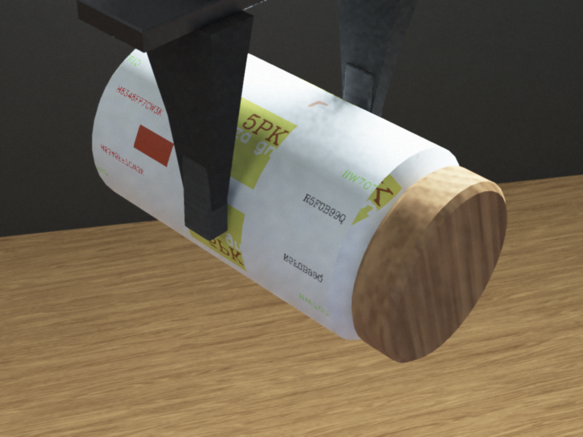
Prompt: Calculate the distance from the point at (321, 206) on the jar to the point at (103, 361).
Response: 78.8 inches

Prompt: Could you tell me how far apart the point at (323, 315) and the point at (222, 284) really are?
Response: 87.5 inches

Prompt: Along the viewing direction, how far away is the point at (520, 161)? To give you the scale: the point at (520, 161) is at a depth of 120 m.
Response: Roughly 117.6 inches. The 120 m figure must have the wrong number or unit.

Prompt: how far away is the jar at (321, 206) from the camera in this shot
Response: 11.2 inches

